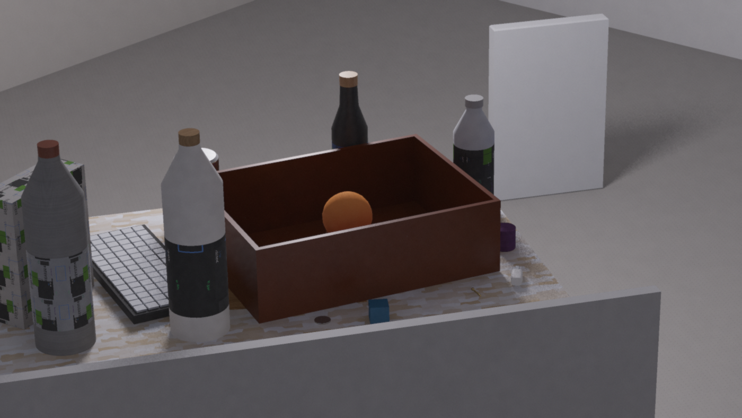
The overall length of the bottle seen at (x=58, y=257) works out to 0.32 m.
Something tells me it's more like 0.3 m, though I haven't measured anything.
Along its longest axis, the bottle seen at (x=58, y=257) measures 0.32 m.
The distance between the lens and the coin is 2.88 m.
